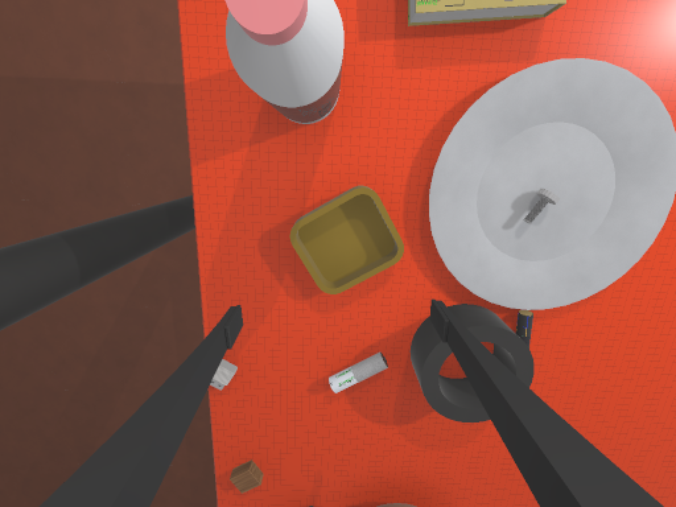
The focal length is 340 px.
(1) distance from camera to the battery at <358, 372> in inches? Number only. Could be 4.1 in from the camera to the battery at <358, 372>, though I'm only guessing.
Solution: 14.2
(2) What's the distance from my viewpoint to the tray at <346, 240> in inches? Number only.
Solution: 13.2
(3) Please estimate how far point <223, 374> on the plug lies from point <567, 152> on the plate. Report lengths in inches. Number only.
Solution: 16.1
